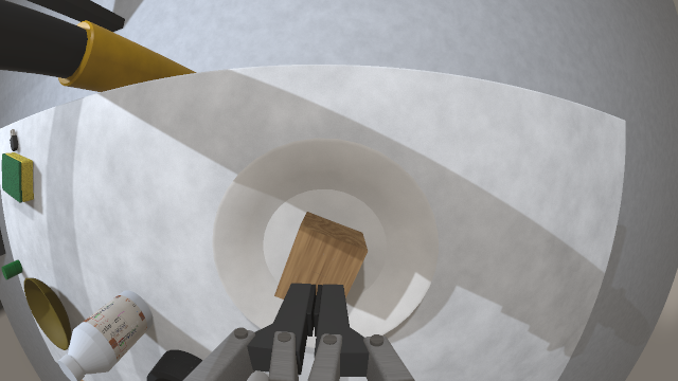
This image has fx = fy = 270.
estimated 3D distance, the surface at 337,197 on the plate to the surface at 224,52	1.104 m
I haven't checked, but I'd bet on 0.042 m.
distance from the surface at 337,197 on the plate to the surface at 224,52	1.104 m
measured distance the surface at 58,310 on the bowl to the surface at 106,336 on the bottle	0.227 m
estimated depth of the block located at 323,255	0.197 m
